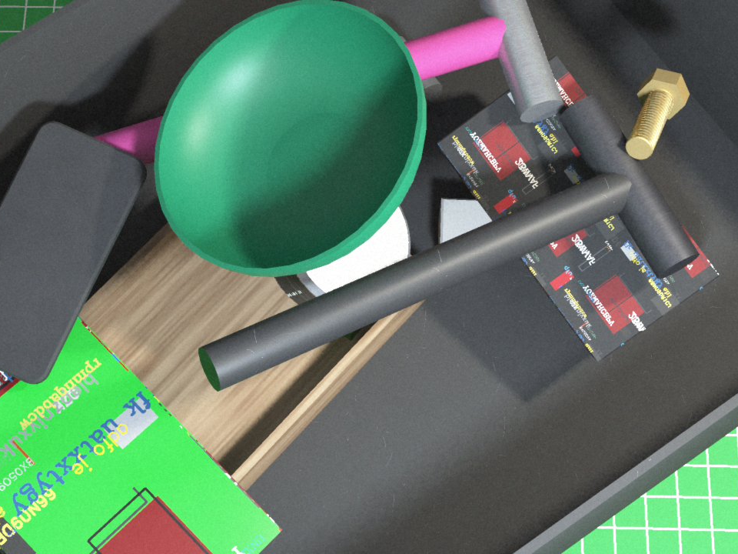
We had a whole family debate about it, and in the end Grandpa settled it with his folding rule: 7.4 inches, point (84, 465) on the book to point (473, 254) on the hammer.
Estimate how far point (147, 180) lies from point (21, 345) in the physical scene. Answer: 5.3 inches.
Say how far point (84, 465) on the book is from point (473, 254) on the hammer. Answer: 7.4 inches.
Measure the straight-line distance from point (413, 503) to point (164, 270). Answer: 6.4 inches.
